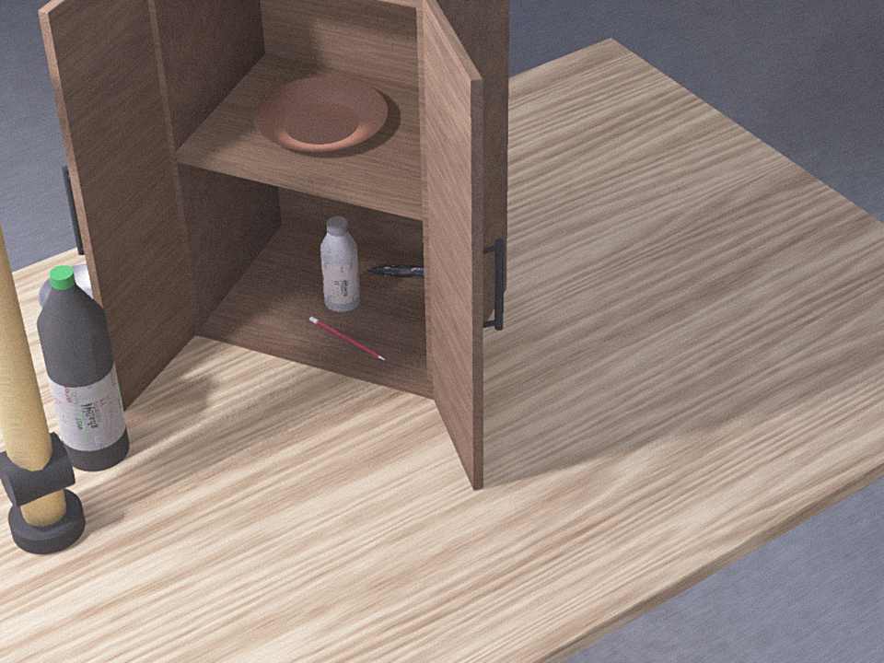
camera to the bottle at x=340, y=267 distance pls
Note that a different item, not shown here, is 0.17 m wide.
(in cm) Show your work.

Physical span ≈ 5.2 cm
Edge pixels: (321, 265), (357, 262)
Span in the image = √((357 - 321)² + (265 - 262)²) = 36 px
Focal length ≈ 1740 px
Depth = focal length · physical span / span in the image = 1740 · 5.2 / 36 = 251.3 cm
